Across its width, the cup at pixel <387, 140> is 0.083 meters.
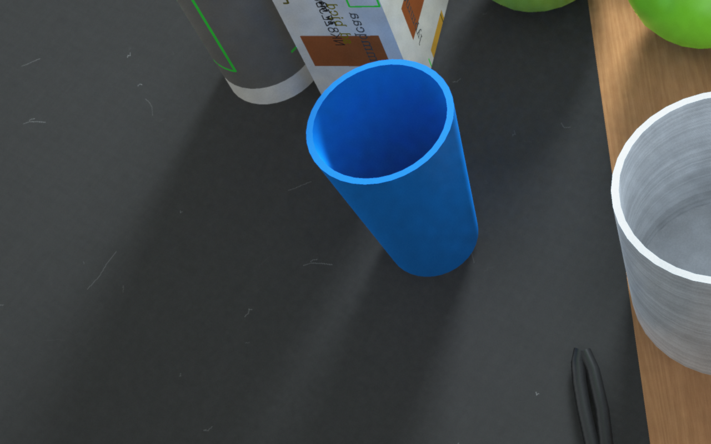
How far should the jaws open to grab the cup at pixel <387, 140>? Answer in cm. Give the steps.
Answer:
Actual size = 8.3 cm (as stated)
There's nothing to calculate: the width is 8.3 cm.
